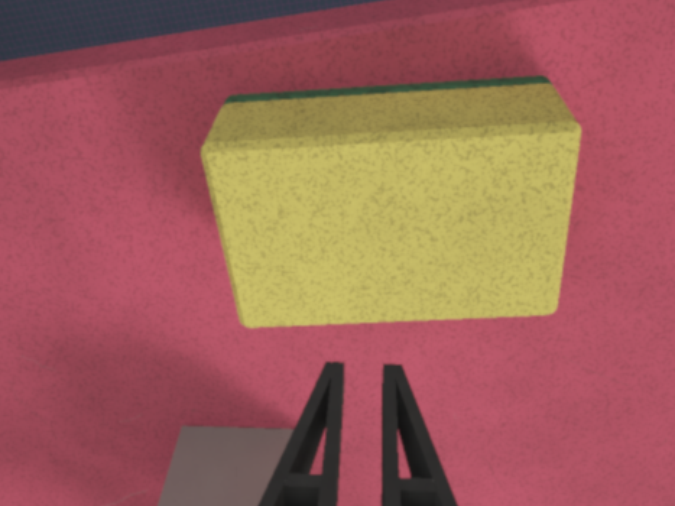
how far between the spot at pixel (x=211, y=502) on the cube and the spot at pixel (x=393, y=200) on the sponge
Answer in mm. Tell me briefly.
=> Roughly 153 mm.
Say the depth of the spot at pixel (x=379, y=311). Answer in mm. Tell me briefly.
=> The depth is 197 mm.
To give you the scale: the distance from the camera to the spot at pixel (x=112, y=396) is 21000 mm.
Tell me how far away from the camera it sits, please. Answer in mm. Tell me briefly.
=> It looks closer to 278 mm, so I'd double-check that 21000 mm.
